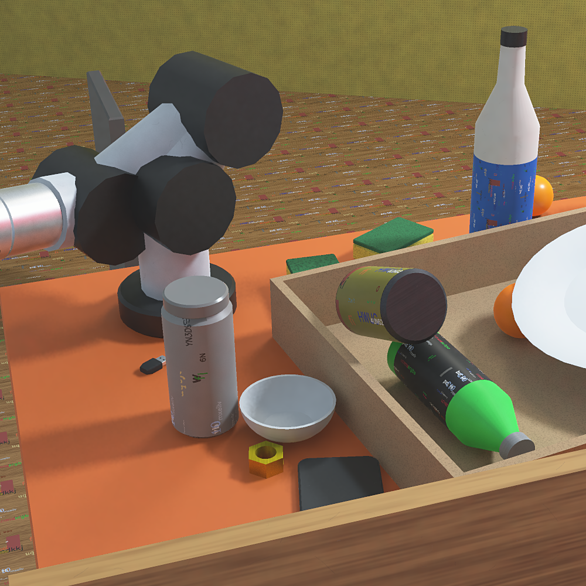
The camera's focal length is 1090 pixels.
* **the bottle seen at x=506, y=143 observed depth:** 1274 millimetres
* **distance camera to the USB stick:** 1183 millimetres
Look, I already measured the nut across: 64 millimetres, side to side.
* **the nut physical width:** 64 millimetres
